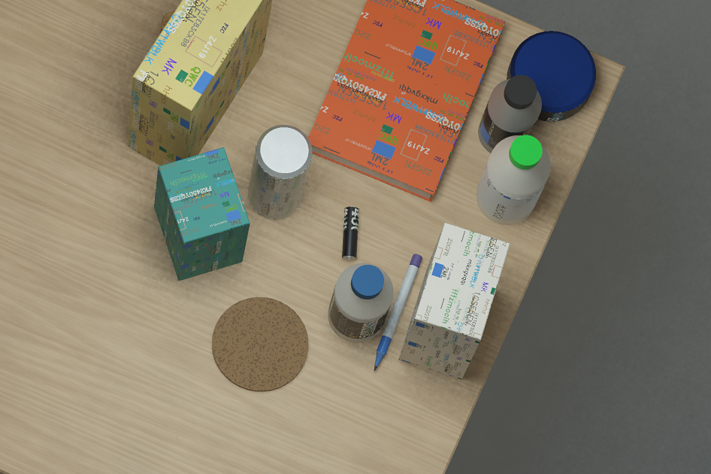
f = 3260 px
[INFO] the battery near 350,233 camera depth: 314 cm.
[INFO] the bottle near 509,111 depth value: 310 cm.
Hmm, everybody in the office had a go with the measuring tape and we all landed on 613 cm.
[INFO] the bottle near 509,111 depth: 613 cm.
